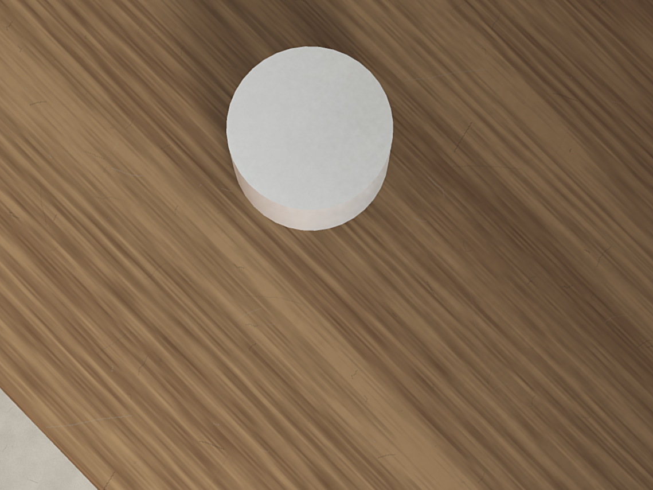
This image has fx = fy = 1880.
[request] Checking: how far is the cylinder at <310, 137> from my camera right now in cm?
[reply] 61
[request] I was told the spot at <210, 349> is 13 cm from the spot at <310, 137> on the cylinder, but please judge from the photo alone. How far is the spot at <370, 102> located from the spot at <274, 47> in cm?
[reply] 6.1
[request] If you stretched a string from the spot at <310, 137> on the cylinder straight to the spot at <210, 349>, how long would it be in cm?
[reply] 8.5
